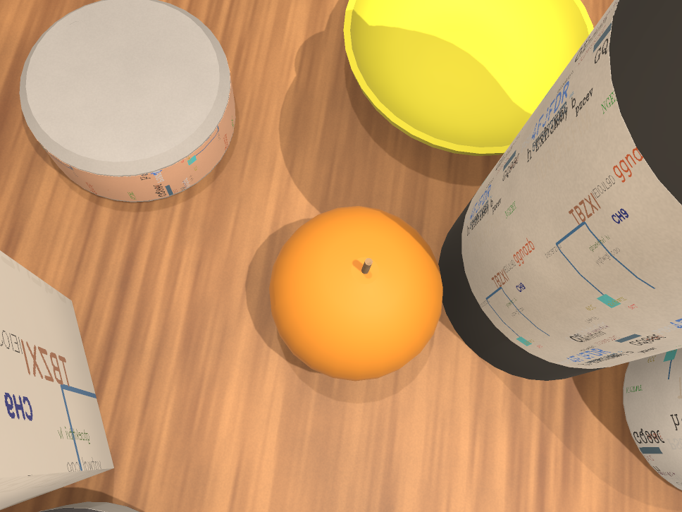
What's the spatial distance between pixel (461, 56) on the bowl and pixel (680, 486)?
21.2 centimetres
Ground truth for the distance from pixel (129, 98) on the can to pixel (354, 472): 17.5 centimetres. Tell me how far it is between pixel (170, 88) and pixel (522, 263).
15.8 centimetres
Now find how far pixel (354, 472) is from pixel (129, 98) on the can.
17.5 centimetres
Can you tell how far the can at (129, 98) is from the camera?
25.1 centimetres
